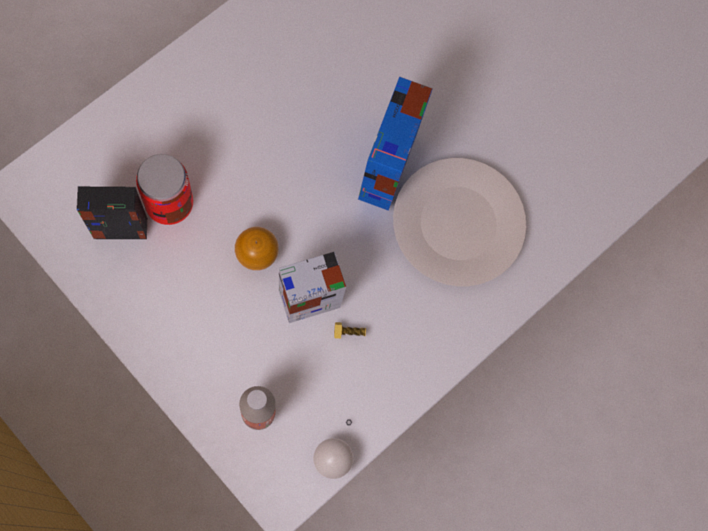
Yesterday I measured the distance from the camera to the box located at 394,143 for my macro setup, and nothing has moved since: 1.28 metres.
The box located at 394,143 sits 1.28 metres from the camera.
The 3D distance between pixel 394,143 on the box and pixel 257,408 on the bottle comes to 0.35 metres.
